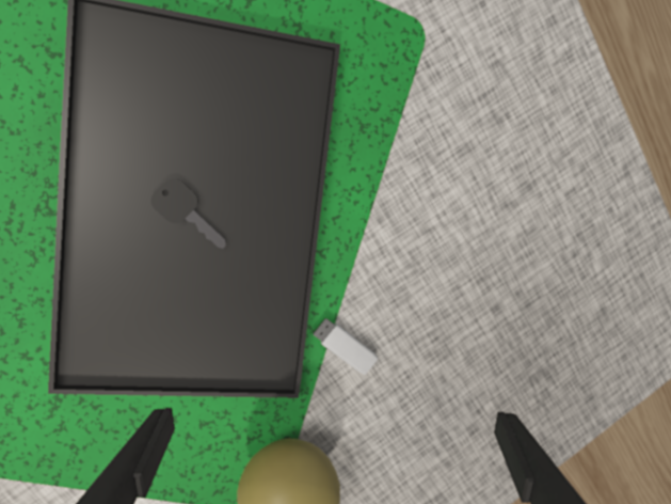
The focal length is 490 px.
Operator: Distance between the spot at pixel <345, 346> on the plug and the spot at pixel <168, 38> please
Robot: It's about 225 mm.
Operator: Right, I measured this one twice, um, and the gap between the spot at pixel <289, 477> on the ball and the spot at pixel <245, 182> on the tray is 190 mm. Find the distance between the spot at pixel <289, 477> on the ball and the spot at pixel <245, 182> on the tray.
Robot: I get 190 mm.
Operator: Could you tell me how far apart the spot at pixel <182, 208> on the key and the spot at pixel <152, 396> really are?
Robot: Straight line: 131 mm.
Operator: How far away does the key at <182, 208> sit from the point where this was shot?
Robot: 315 mm.
